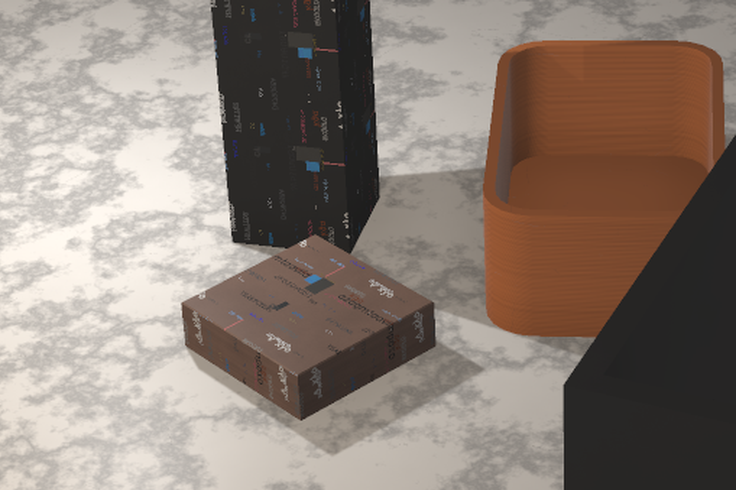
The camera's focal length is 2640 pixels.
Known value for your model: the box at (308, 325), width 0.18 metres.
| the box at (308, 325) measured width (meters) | 0.18 |
